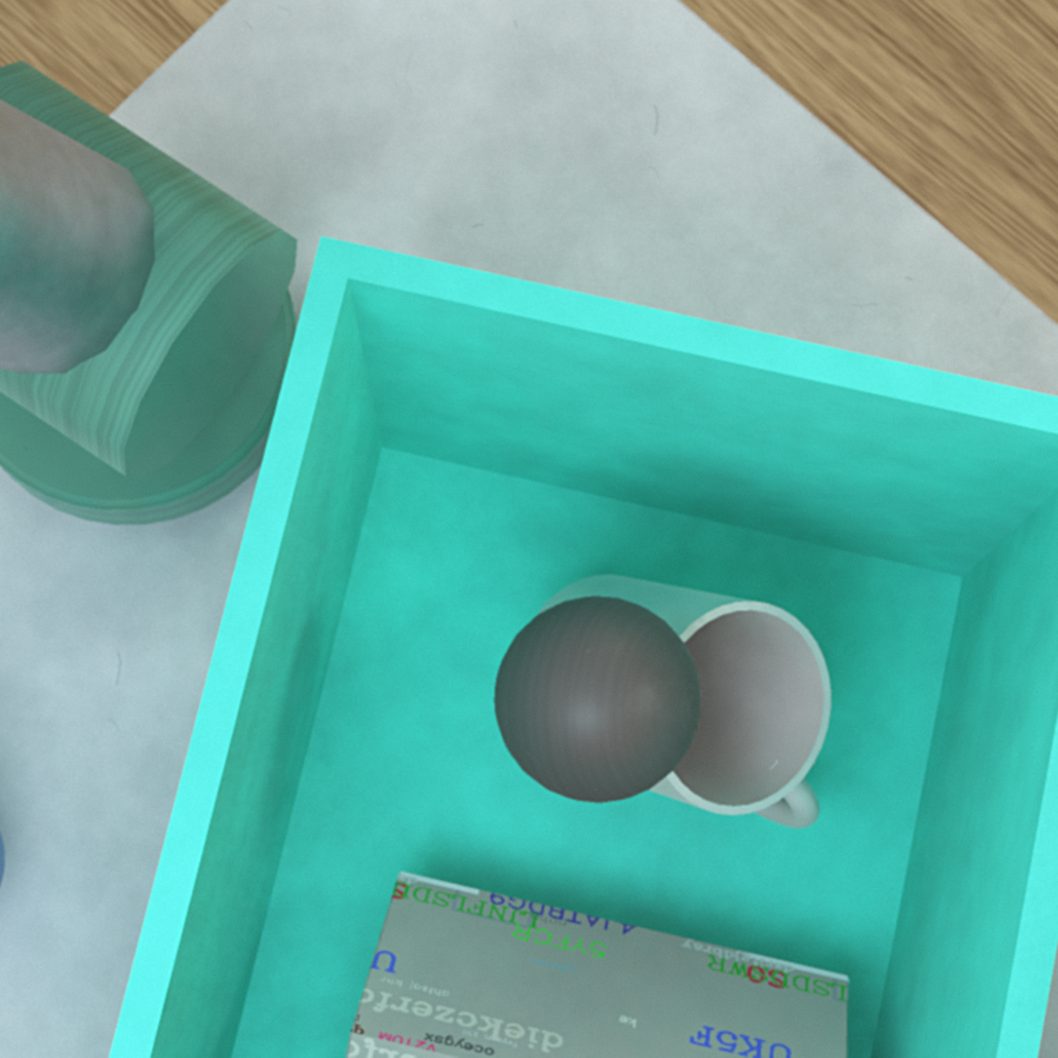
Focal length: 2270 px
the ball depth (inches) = 27.6
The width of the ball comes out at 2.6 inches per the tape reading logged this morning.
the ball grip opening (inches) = 2.6
